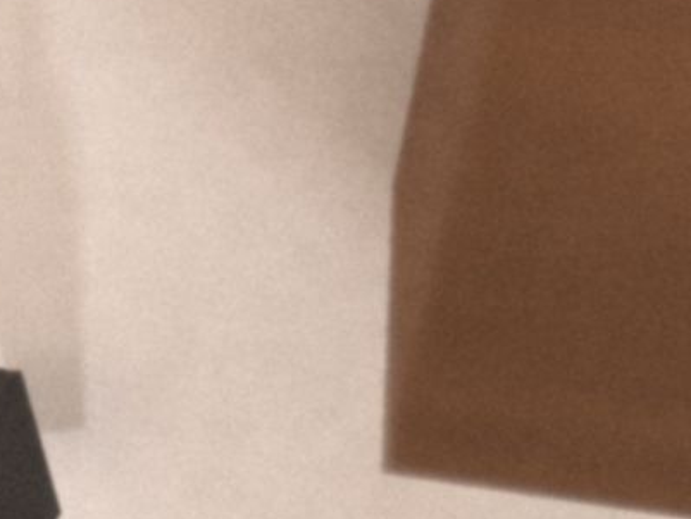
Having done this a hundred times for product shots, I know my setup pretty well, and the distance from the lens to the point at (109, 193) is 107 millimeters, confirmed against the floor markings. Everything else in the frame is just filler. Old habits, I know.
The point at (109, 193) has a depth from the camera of 107 millimeters.
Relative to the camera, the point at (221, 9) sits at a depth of 95 millimeters.
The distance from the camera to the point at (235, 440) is 125 millimeters.
